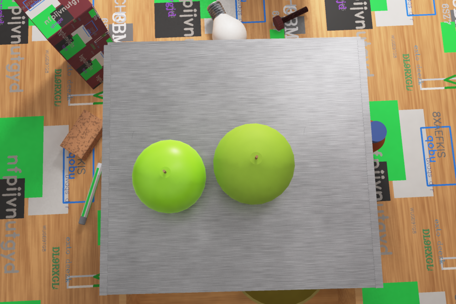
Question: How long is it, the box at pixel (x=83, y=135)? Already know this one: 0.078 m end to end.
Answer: It's 0.078 m long.

